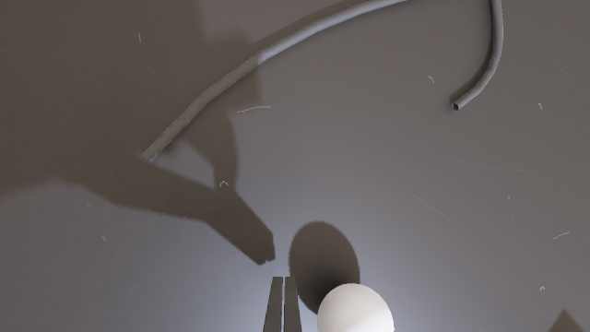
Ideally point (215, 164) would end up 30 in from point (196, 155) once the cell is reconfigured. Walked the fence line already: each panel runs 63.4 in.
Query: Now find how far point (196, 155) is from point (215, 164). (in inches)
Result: 0.3 in
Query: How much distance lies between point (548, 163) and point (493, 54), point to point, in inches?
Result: 2.8 in
